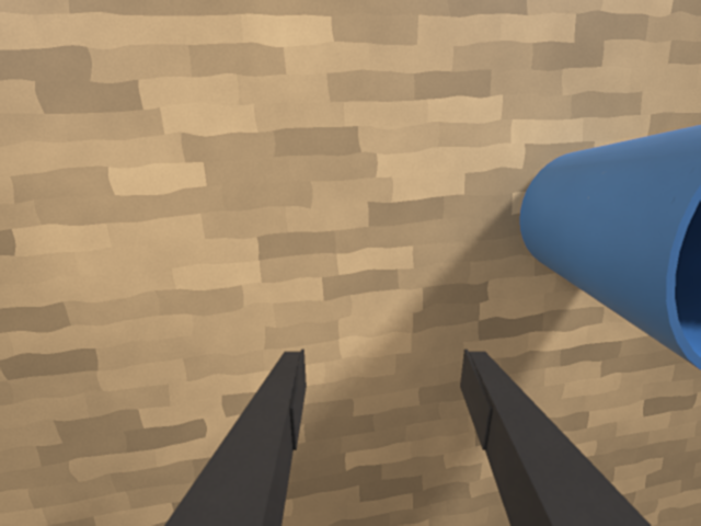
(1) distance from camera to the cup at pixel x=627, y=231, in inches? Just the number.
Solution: 5.5
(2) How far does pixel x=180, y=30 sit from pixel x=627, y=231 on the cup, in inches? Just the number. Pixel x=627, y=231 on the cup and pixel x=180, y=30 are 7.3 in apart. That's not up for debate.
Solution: 7.3
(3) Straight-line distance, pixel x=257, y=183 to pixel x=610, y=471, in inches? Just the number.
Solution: 11.4
